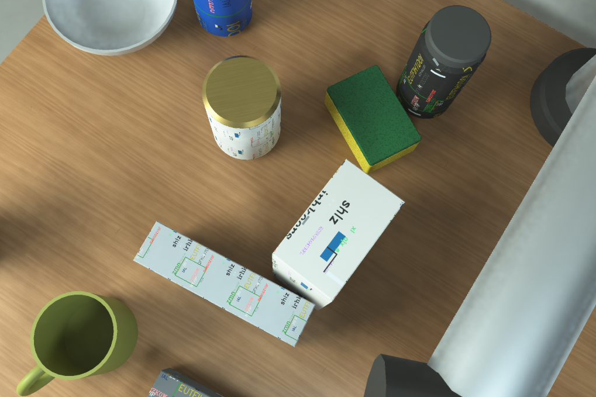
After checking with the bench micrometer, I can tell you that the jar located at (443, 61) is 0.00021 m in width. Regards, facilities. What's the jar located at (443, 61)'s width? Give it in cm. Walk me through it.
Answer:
0.00021 m can't be right, so I'll go by the picture.
Distance: about 56.3 cm
Edges: (416, 42), (467, 80)
Apparent span = sqrt((467 - 416)^2 + (80 - 42)^2) = 64 px
Focal length: about 590 px
True span = distance * apparent span / focal length = 56.3 * 64 / 590 = 6.1 cm
